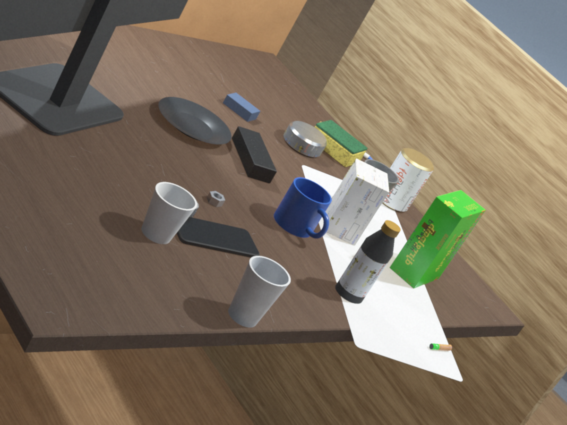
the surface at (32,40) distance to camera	2.17m.
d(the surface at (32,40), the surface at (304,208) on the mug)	0.61m.
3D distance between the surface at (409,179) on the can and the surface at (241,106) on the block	0.36m.
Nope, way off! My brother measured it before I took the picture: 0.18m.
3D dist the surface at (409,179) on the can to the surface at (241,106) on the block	0.18m.
